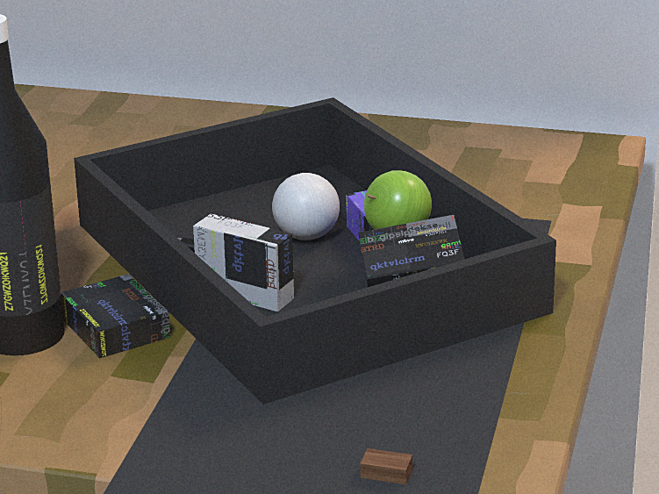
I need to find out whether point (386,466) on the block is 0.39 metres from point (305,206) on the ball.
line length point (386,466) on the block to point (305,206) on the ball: 0.4 metres
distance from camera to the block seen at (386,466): 1.36 metres
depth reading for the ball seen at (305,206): 1.69 metres
